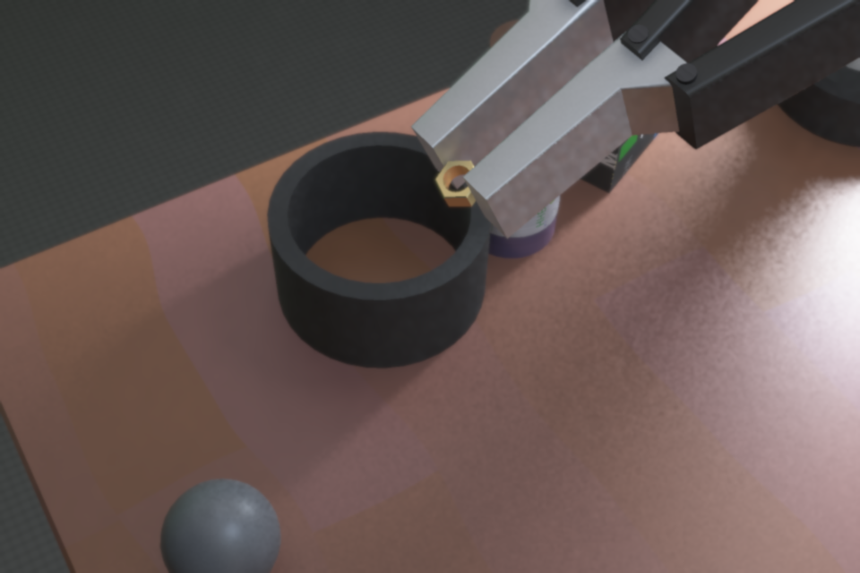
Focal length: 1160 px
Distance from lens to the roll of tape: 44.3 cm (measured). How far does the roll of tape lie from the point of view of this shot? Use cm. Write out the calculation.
Distance = 44.3 cm (your figure)
There's nothing to calculate: the depth is 44.3 cm.
